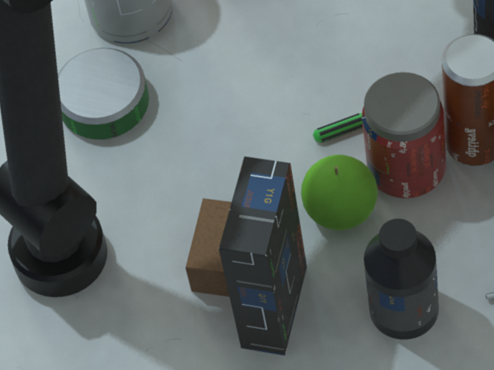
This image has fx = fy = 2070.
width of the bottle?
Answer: Roughly 0.06 metres.
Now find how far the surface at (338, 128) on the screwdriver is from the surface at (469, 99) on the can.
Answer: Roughly 0.16 metres.
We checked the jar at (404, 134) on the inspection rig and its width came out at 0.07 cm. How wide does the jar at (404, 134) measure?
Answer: It looks closer to 0.07 metres, so I'd double-check that 0.07 cm.
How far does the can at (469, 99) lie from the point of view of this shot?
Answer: Roughly 1.74 metres.
